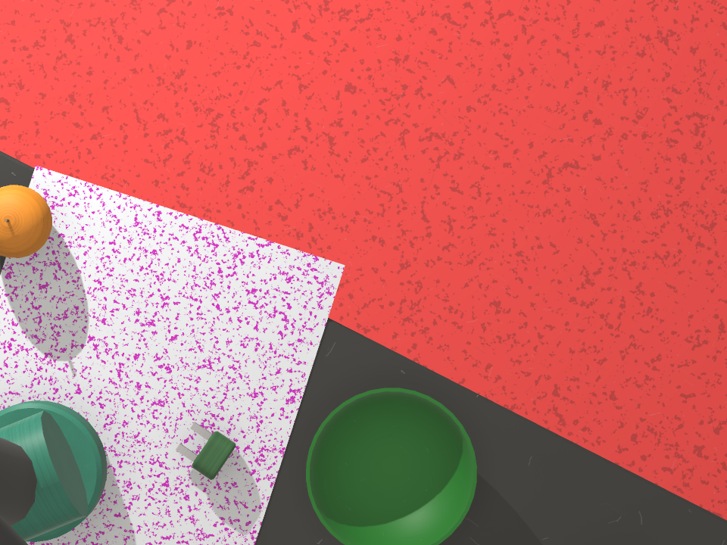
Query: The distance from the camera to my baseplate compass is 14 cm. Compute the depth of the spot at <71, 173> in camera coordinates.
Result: 222 cm.
